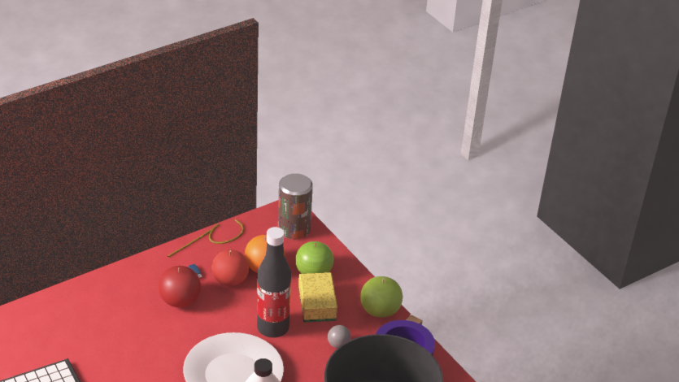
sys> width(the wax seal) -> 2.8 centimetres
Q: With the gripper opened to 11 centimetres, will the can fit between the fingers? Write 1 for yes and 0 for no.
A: 1
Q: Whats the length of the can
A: 13 centimetres.
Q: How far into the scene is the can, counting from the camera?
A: 263 centimetres.
